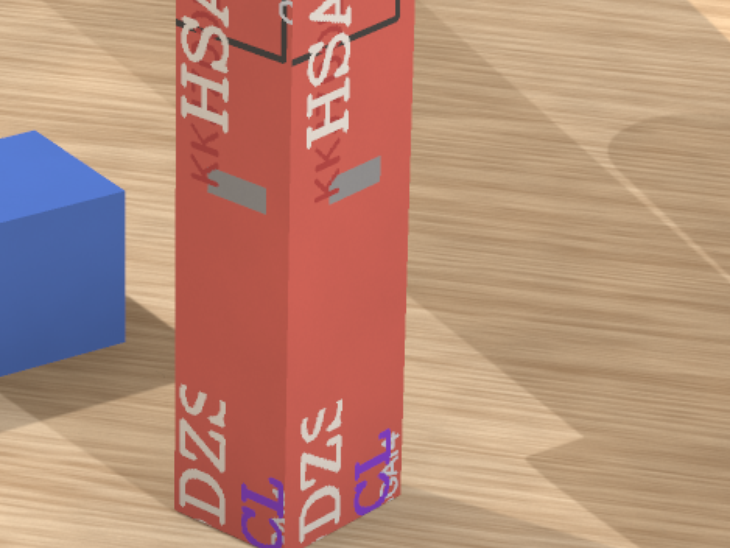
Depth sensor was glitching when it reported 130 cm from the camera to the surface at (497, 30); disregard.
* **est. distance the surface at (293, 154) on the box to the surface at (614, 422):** 16 cm
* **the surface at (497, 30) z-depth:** 139 cm
